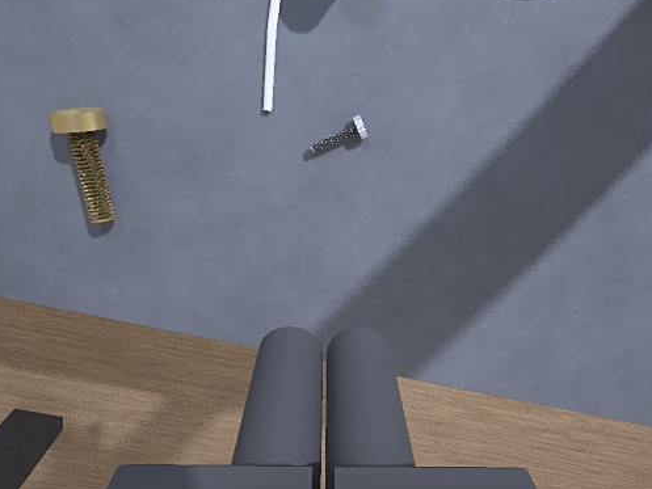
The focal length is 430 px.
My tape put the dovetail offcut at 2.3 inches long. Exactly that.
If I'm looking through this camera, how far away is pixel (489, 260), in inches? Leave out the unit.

15.3

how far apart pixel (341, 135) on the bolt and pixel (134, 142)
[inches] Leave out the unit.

6.7

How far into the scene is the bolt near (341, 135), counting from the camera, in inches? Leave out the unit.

13.2

